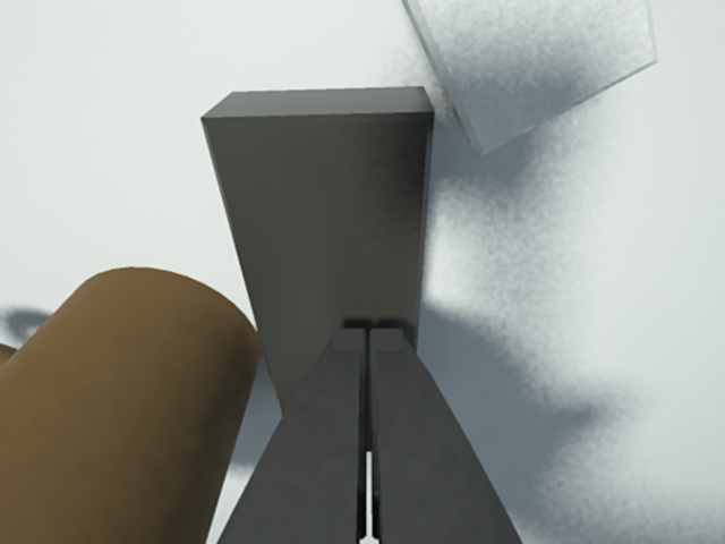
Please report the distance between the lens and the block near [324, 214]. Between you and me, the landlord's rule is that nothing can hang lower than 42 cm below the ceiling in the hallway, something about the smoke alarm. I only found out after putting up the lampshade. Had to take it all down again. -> Maybe 9 cm.
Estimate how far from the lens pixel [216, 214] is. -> I'd estimate 12 cm.
